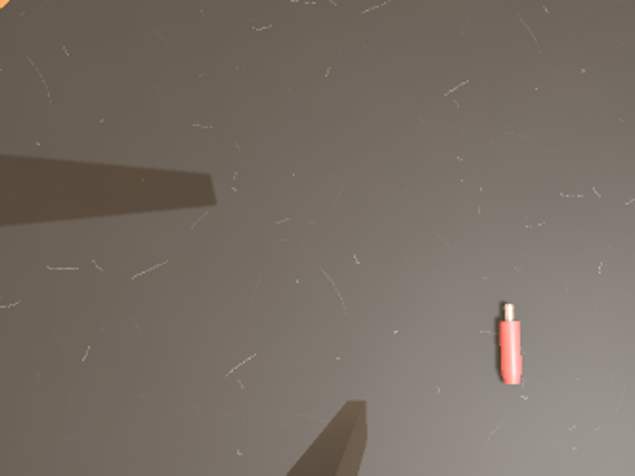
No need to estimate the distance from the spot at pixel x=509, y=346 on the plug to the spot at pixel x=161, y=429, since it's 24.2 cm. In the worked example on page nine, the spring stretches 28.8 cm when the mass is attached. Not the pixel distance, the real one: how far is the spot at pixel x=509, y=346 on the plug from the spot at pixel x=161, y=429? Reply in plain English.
Going straight from the spot at pixel x=509, y=346 on the plug to the spot at pixel x=161, y=429 covers 24.2 cm.
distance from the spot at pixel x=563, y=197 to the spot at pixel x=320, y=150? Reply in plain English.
The Euclidean distance from the spot at pixel x=563, y=197 to the spot at pixel x=320, y=150 measures 19.1 cm.
